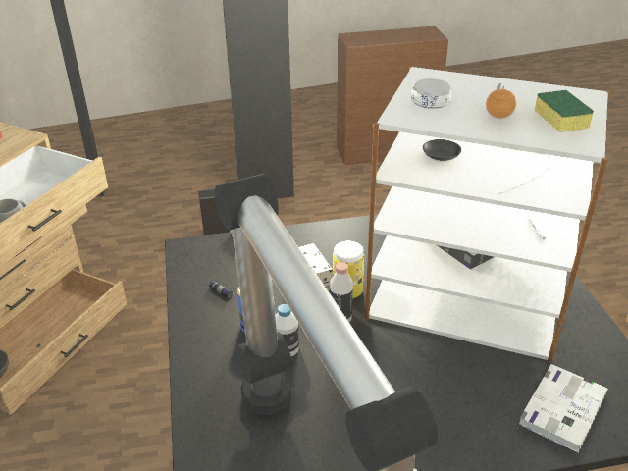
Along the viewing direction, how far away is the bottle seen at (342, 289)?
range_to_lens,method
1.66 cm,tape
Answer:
I think there's been a mix-up: it looks like 1.66 meters, not 1.66 cm.
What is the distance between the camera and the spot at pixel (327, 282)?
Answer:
1.8 meters
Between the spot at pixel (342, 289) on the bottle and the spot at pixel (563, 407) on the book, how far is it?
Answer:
0.55 meters
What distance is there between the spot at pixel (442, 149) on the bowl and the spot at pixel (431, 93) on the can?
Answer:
0.18 meters
